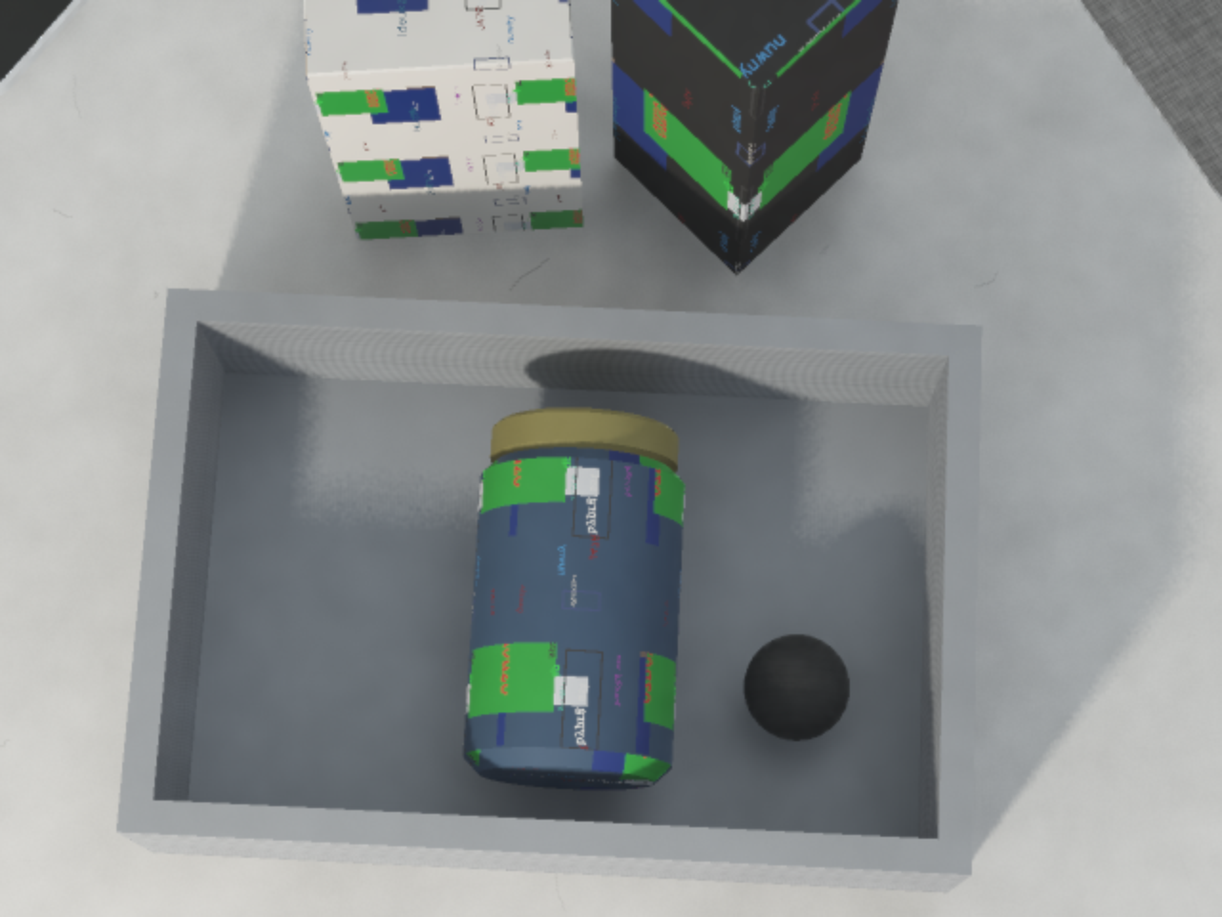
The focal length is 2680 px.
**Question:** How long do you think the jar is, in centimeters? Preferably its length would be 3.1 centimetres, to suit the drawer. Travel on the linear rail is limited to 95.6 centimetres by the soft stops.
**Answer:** 13.9 centimetres

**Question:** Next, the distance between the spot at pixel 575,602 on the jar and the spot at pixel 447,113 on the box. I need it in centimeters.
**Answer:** 17.9 centimetres

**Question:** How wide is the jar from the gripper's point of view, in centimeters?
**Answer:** 7.4 centimetres

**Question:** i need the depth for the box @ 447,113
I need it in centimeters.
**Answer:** 94.2 centimetres

